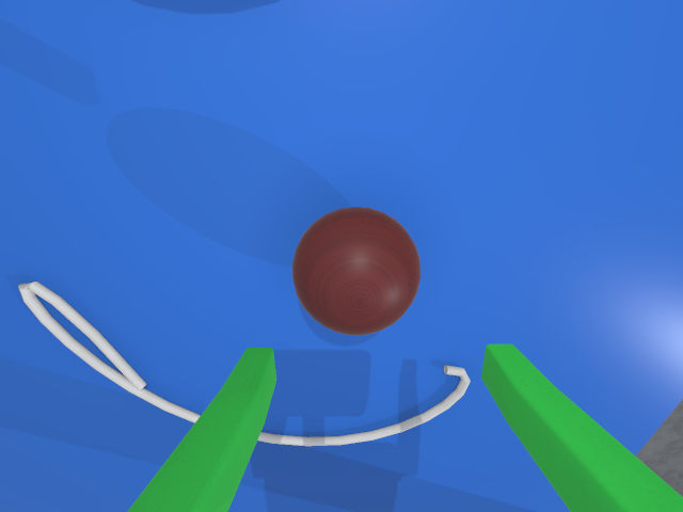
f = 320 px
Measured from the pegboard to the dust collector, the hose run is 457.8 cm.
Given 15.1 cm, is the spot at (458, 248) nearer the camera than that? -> nope
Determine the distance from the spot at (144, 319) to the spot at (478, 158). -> 21.8 cm
